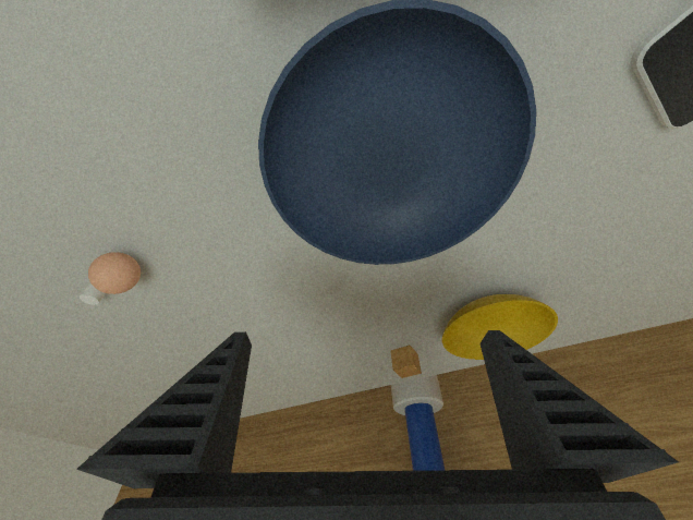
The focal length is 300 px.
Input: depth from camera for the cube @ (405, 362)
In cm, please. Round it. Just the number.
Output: 41
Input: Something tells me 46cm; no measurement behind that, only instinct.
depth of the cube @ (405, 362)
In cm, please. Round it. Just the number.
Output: 41
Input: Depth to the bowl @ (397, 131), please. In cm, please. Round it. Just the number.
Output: 21
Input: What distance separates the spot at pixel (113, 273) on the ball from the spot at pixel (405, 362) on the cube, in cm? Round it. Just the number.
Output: 35
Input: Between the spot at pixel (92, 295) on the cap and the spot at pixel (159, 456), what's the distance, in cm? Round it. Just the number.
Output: 32
